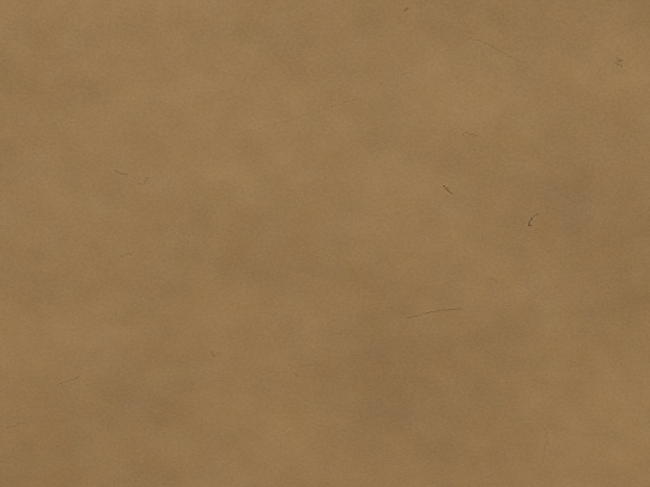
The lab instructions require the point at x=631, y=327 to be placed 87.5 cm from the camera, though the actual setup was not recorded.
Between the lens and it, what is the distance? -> 83.7 cm
